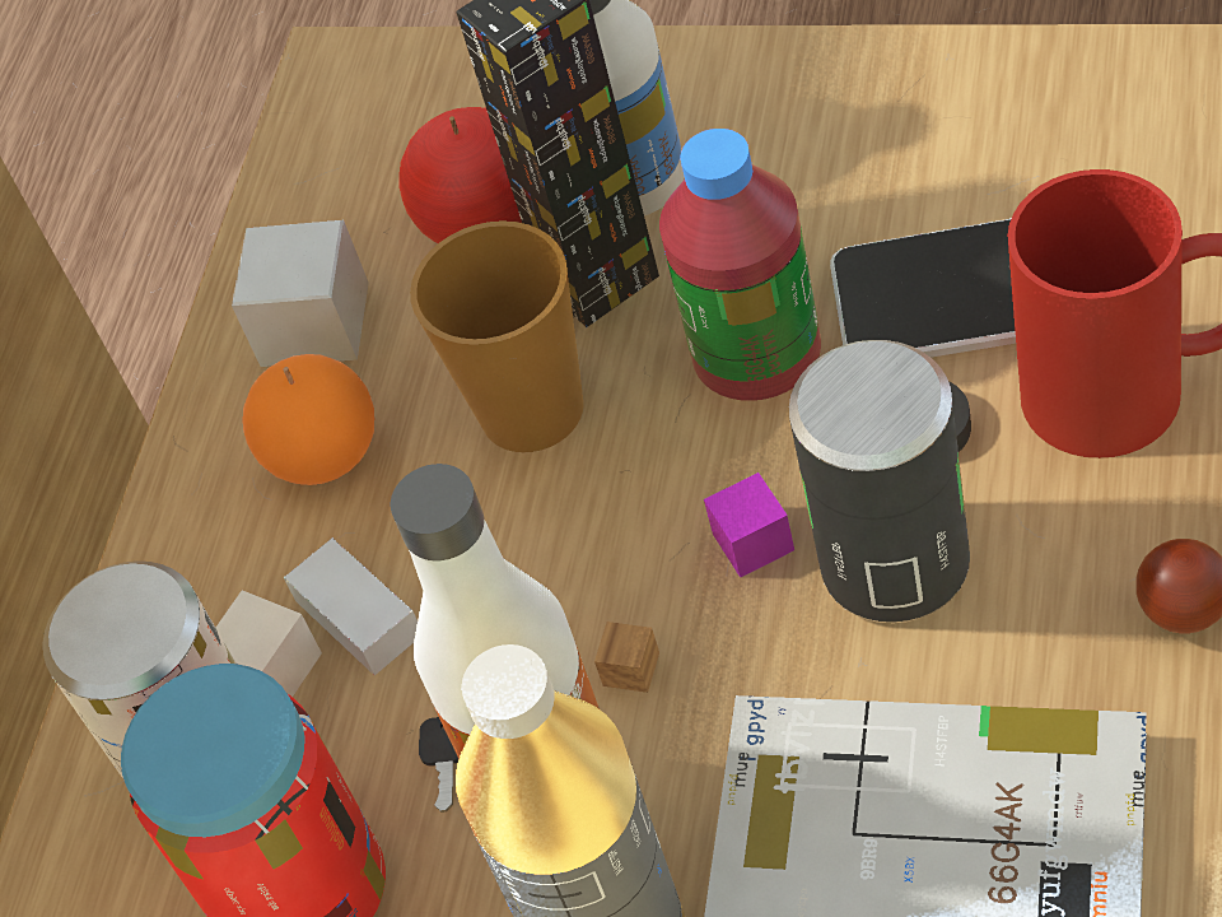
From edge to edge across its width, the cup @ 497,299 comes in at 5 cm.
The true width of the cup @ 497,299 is 5 cm.
